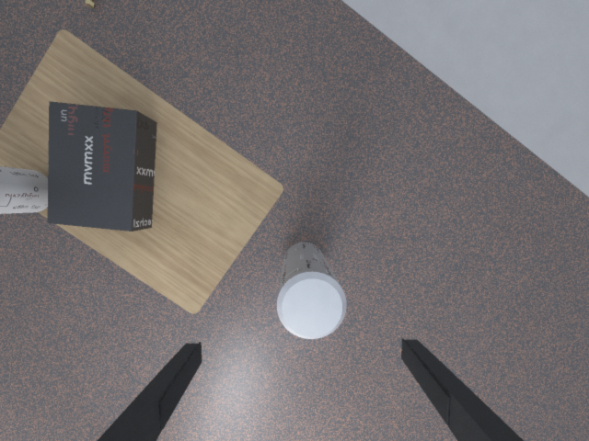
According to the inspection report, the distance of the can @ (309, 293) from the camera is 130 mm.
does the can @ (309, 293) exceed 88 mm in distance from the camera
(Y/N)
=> Y
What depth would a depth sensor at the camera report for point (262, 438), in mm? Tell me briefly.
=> 249 mm from the camera.
